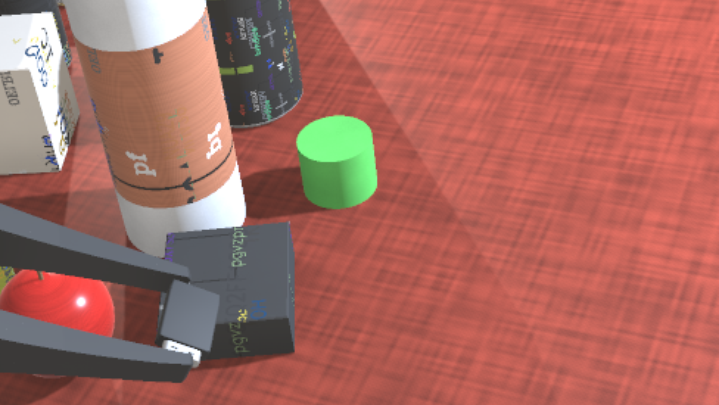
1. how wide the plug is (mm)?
25 millimetres.
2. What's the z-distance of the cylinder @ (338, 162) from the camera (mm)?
821 millimetres.
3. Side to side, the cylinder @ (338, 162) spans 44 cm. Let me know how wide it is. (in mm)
That 44 cm doesn't fit this picture. I'd estimate 44 millimetres.
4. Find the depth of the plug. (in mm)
634 millimetres.
